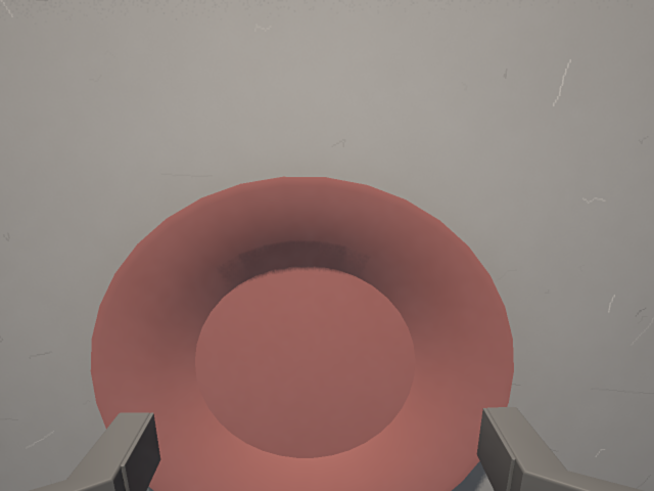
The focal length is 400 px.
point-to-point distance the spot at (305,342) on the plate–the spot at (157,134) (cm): 9
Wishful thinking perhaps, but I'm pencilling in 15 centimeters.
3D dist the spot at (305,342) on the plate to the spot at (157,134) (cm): 9
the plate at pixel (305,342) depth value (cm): 16
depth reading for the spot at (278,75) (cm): 14
